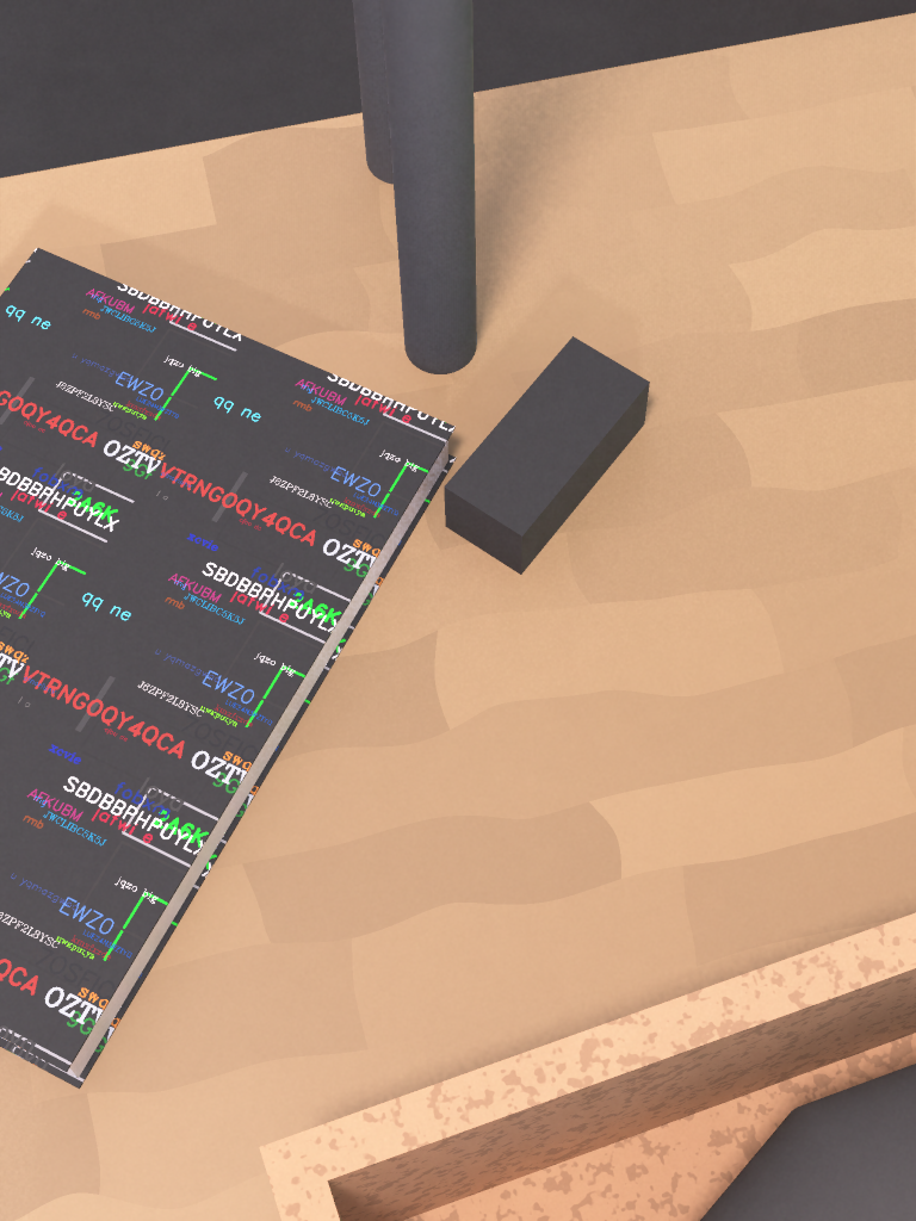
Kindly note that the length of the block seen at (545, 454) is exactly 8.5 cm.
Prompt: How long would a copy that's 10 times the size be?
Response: 85 cm

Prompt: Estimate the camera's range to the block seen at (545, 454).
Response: about 71.8 cm

